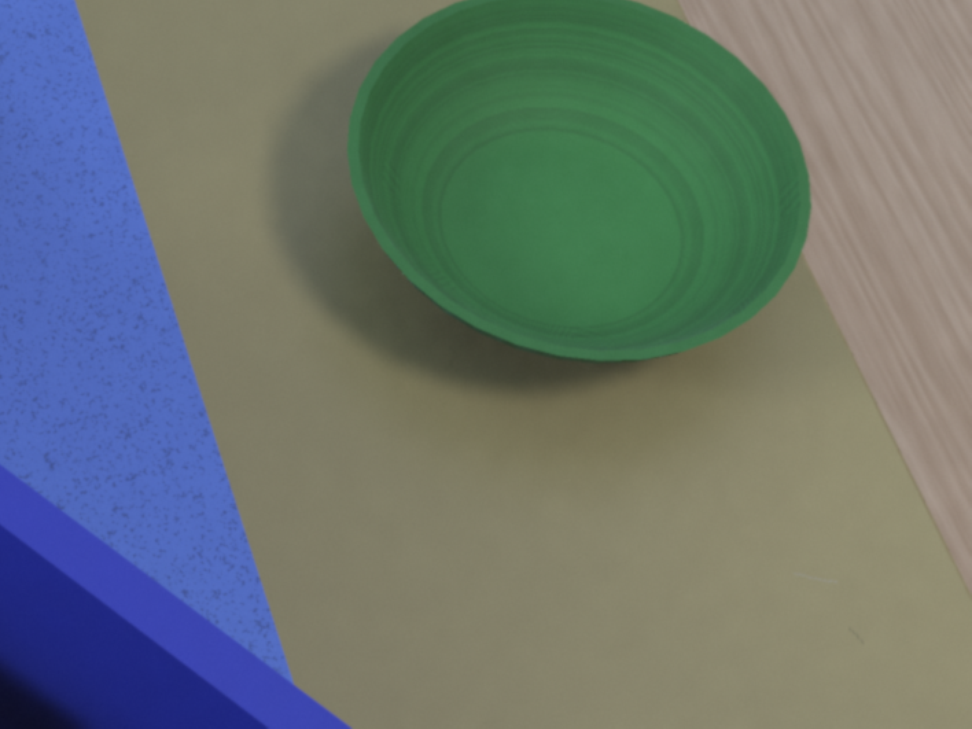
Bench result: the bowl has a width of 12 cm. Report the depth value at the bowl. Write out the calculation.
Real span: about 12.0 cm (your figure)
Edges: (360, 88), (796, 263)
Apparent span = sqrt((796 - 360)^2 + (263 - 88)^2) = 470 px
Focal length: about 2270 px
Depth = focal length * real span / apparent span = 2270 * 12.0 / 470 = 58.0 cm
